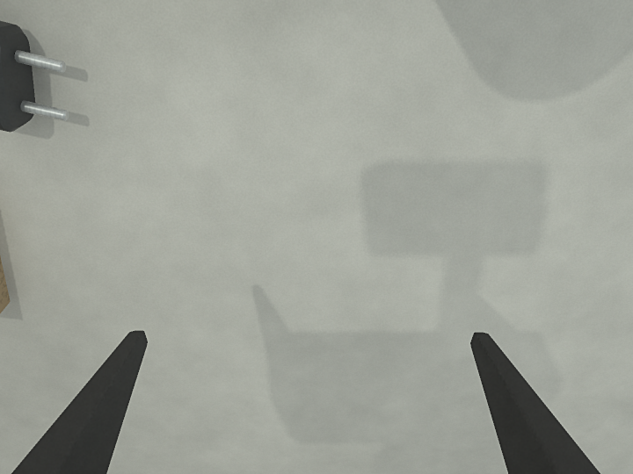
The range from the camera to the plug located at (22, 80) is 6.3in.
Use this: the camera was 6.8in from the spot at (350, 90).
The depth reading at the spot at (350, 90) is 6.8in.
